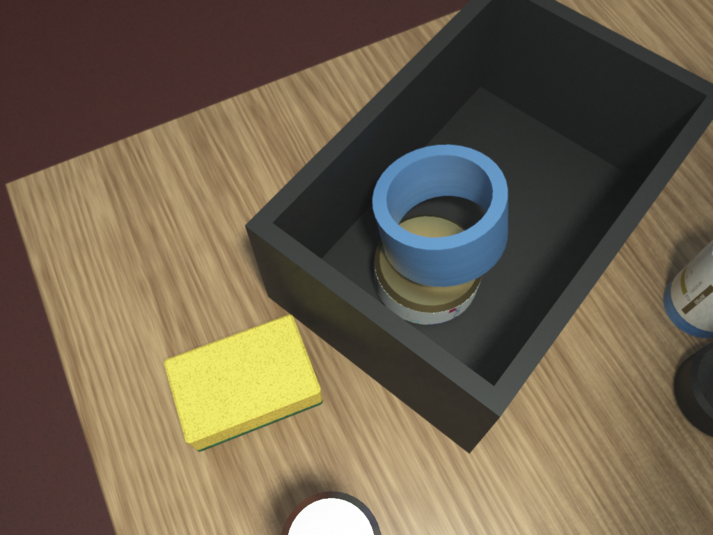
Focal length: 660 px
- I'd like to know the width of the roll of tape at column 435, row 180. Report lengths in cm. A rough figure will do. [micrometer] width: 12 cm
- 12 cm wide.
